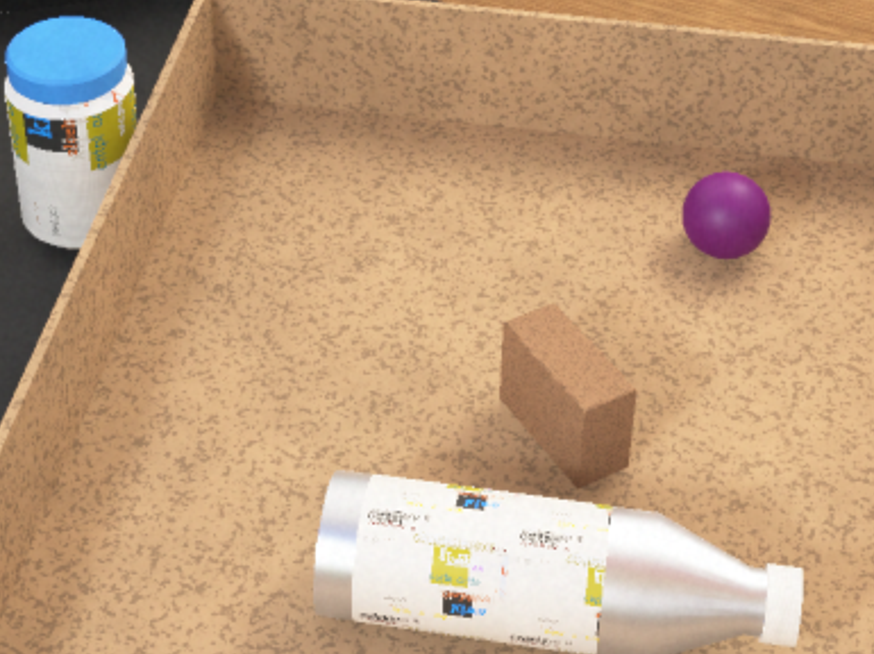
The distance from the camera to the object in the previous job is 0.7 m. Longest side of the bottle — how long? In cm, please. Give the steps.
Distance from the camera ≈ 76.1 cm
Edge pixels: (317, 540), (801, 609)
Size in the image = √((801 - 317)² + (609 - 540)²) = 489 px
Focal length ≈ 1990 px
Actual size = distance from the camera × size in the image / focal length = 76.1 × 489 / 1990 = 18.7 cm
